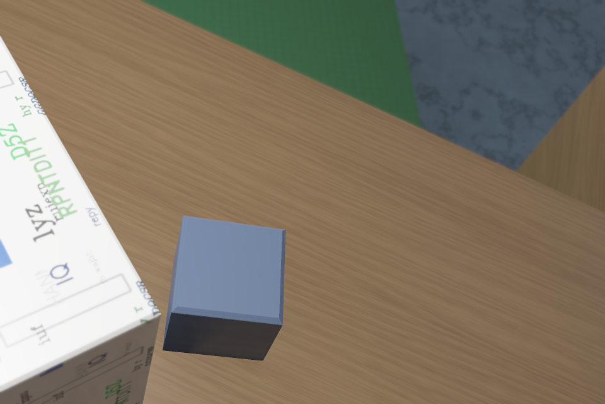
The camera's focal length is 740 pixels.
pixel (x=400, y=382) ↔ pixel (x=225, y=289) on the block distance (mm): 69
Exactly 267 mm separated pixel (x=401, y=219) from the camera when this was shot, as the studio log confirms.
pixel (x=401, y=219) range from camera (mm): 267
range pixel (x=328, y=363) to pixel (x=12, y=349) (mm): 117
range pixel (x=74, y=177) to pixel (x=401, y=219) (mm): 140
